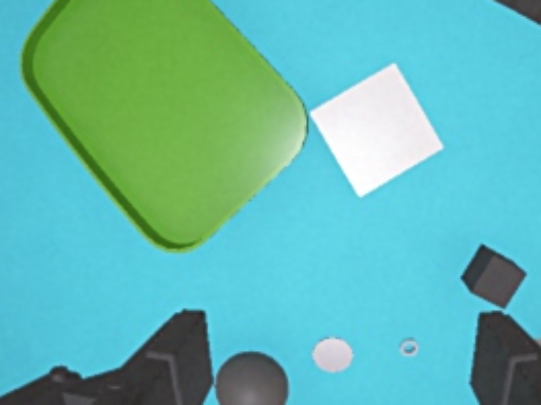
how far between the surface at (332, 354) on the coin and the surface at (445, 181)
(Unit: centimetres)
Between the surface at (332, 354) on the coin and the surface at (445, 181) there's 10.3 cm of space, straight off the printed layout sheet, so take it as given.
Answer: 10.3 cm.
